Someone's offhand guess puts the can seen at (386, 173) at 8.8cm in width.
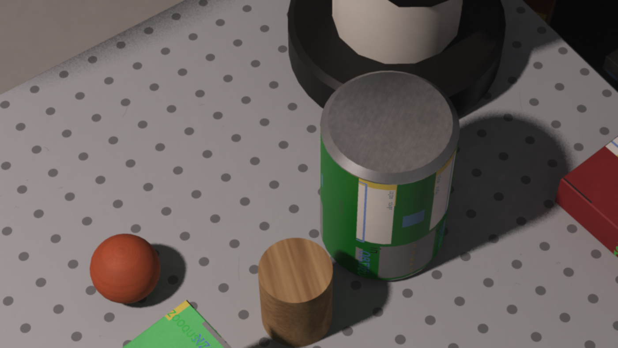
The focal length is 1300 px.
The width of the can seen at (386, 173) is 7.2cm.
